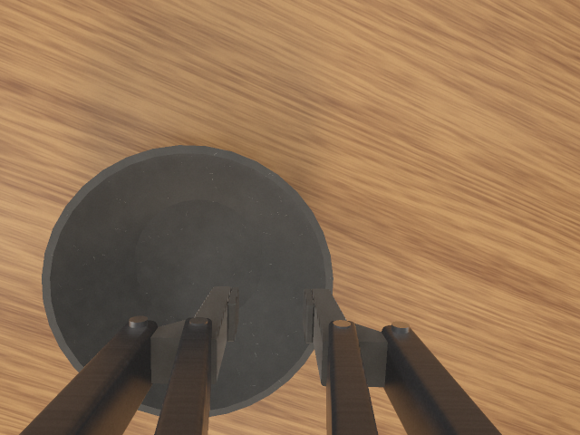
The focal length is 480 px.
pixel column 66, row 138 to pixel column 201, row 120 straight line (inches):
2.3
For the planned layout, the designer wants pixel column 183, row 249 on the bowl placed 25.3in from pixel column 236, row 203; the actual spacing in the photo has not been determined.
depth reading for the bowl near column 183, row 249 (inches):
8.7
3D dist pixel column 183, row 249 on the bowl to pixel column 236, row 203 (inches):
1.3
